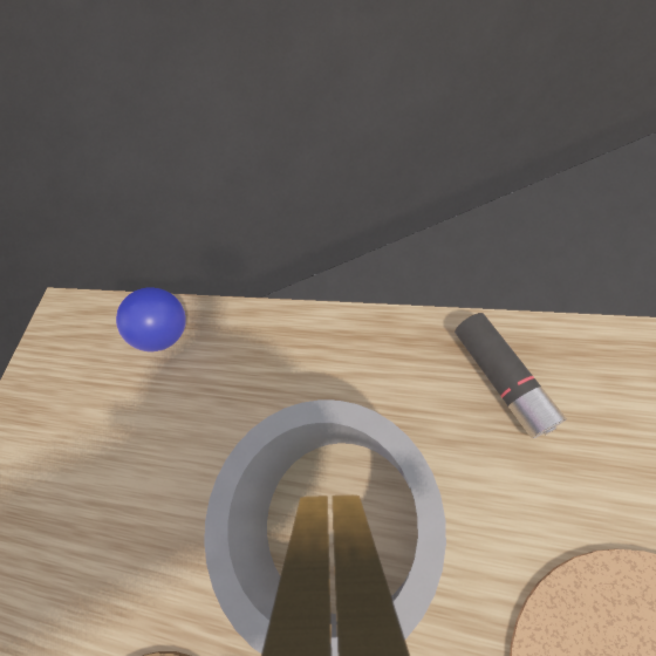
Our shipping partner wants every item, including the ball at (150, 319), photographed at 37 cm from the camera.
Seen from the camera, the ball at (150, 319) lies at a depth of 24 cm.
